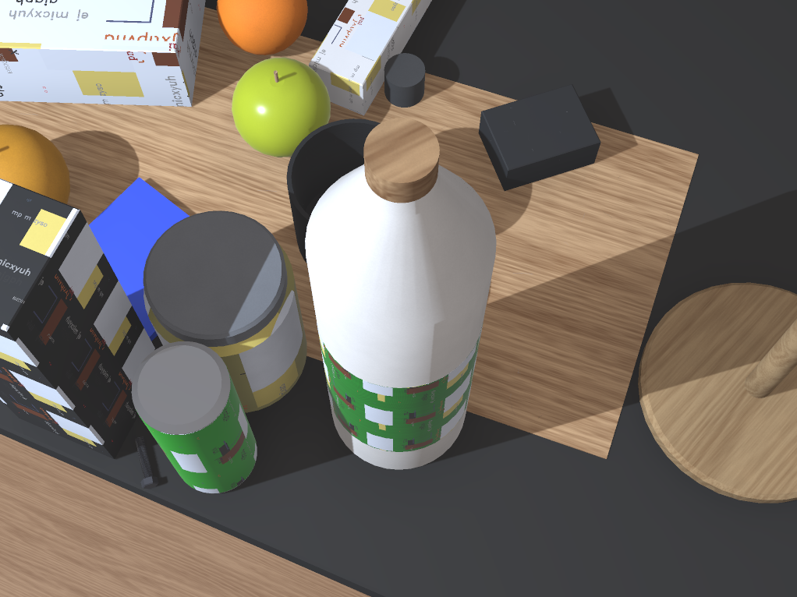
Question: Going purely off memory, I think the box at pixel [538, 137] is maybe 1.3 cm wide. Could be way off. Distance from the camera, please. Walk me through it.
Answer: Physical size ≈ 7.4 cm
Edge pixels: (487, 152), (590, 121)
Size in pixels = √((590 - 487)² + (152 - 121)²) = 108 px
Focal length ≈ 1110 px
Depth = focal length × physical size / size in pixels = 1110 × 7.4 / 108 = 76.1 cm
